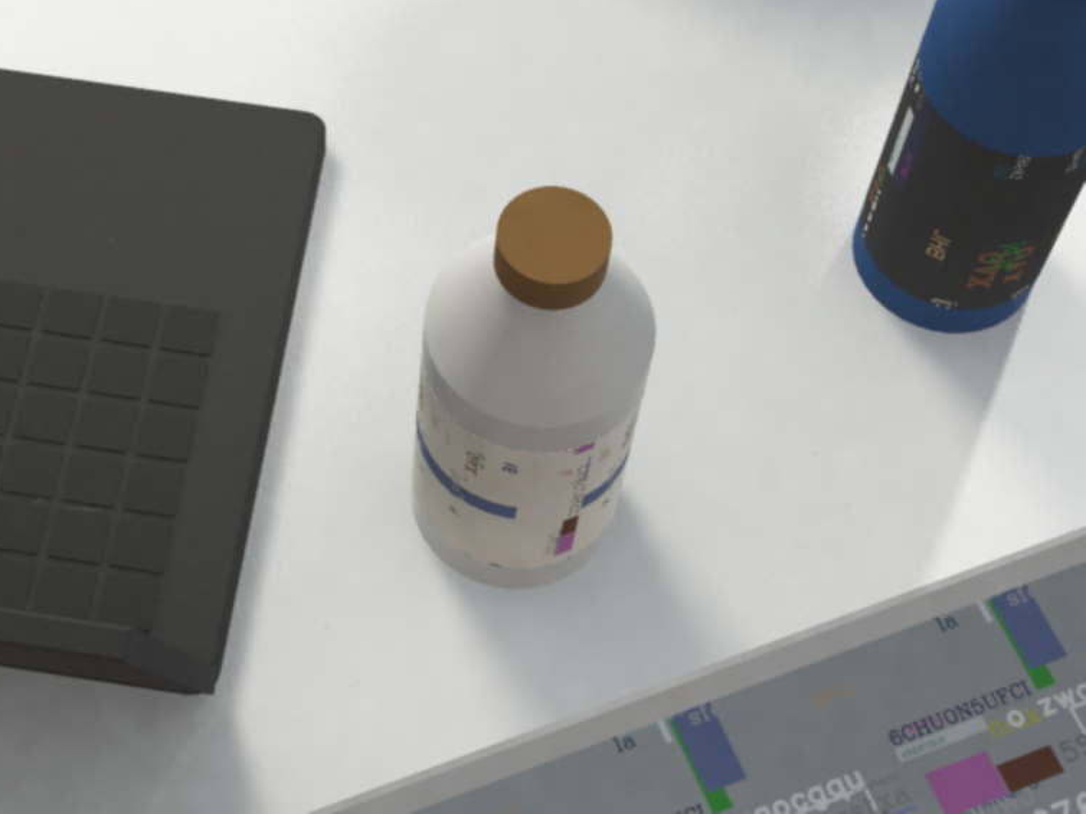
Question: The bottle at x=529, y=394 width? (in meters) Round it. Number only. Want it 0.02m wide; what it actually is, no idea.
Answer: 0.06

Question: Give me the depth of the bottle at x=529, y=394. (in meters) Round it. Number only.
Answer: 0.63

